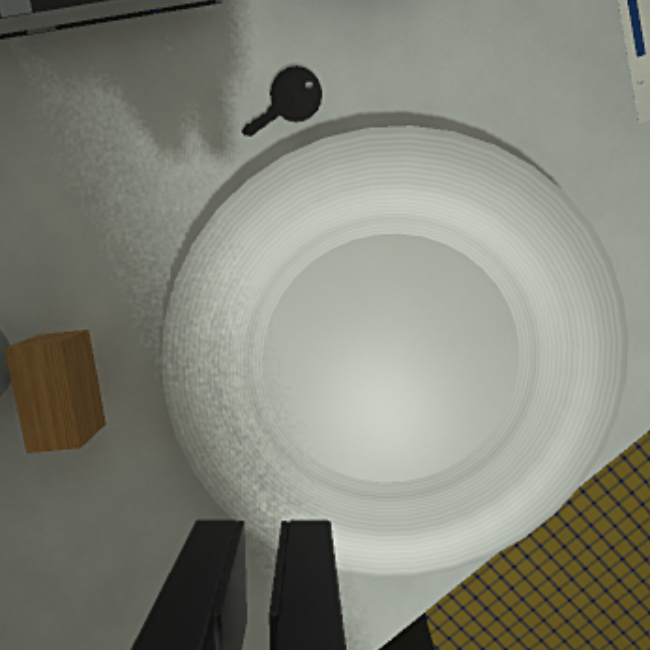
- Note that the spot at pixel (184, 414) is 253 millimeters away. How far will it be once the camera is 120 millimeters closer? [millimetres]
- 133 millimeters
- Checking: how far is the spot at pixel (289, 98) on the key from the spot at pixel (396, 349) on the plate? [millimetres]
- 126 millimeters
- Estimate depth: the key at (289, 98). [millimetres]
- 238 millimeters
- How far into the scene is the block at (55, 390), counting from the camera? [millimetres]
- 235 millimeters
